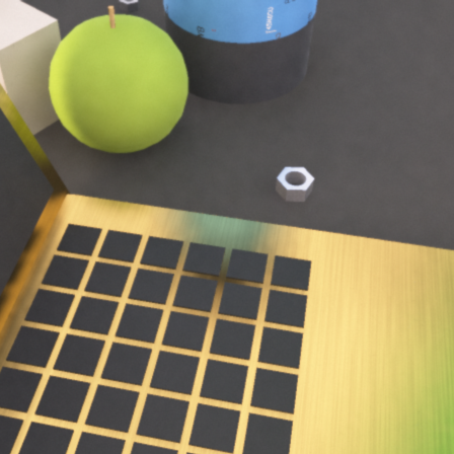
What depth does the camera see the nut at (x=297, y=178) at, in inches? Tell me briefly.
About 12.9 inches from the camera.
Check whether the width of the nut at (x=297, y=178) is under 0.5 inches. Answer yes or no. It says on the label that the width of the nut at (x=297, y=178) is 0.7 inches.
No
